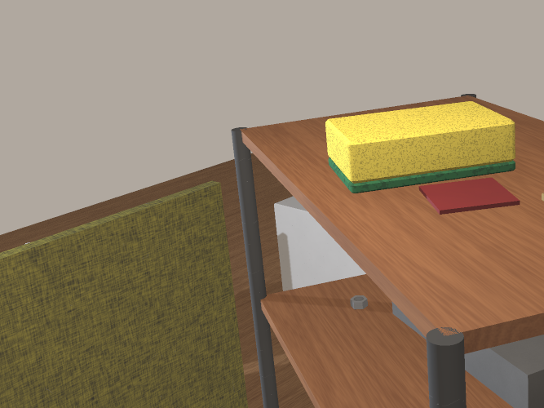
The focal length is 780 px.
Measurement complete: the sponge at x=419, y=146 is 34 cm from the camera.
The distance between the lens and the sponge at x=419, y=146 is 34 cm.
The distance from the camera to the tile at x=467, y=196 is 32 cm.
